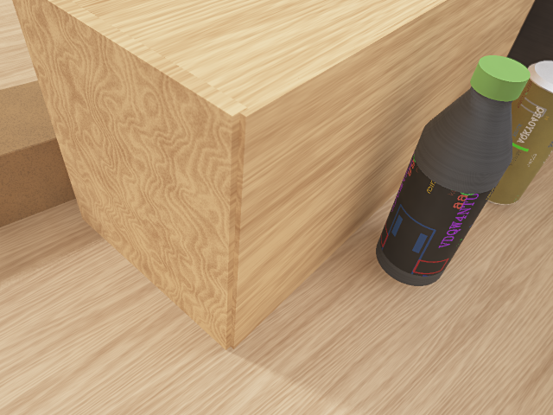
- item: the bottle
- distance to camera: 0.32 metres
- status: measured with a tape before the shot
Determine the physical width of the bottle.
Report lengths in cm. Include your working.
Depth = 32.0 cm (as stated)
Opposite edges: (416, 146), (492, 192)
Size in pixels = √((492 − 416)² + (192 − 146)²) = 89 px
Focal length ≈ 460 px
Physical size = depth × size in pixels / focal length = 32.0 × 89 / 460 = 6.2 cm
